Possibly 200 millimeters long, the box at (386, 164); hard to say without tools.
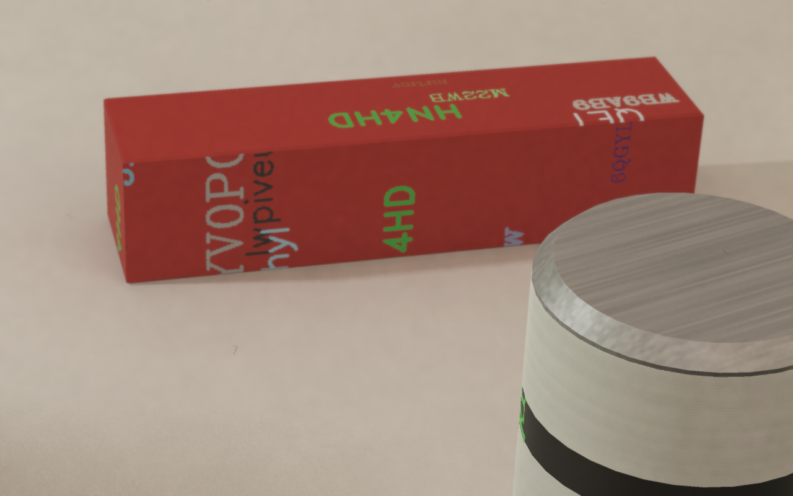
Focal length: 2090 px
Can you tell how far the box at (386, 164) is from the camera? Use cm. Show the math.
True size ~ 18.6 cm
Opposite edges: (107, 191), (700, 146)
Size in pixels = sqrt((700 - 107)**2 + (191 - 146)**2) = 595 px
Distance from the camera = focal length * true size / size in pixels = 2090 * 18.6 / 595 = 65.3 cm
